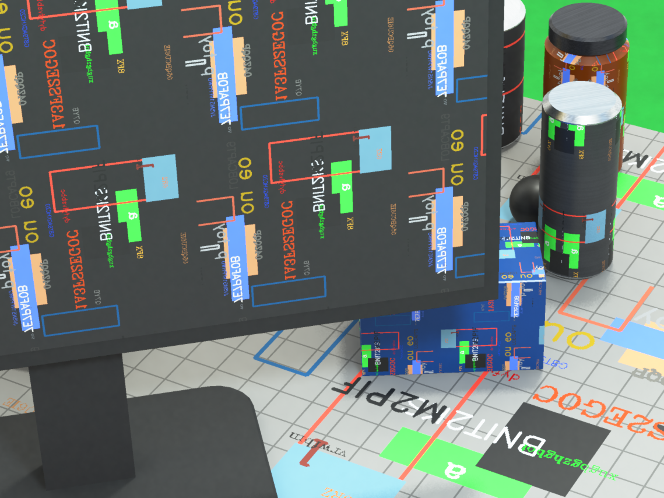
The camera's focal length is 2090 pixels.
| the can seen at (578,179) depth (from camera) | 1.4 m. |
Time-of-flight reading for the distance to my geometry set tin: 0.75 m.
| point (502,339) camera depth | 1.36 m. |
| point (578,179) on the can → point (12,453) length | 0.42 m. |
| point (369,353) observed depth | 1.37 m. |
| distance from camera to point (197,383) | 1.38 m. |
